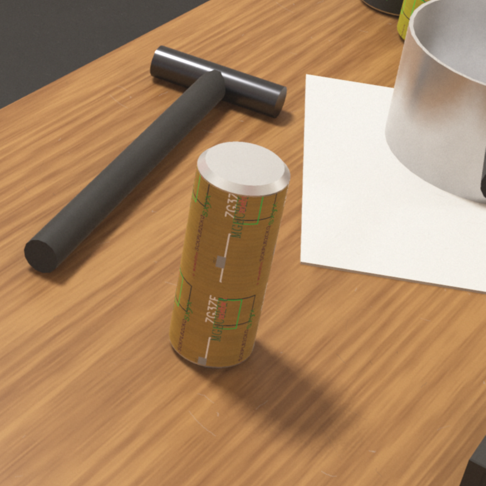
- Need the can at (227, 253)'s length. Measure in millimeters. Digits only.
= 139
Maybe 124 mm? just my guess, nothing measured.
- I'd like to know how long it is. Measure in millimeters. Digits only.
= 139
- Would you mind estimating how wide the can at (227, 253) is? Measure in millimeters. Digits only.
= 52
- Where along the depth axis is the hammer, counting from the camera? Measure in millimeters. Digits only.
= 941
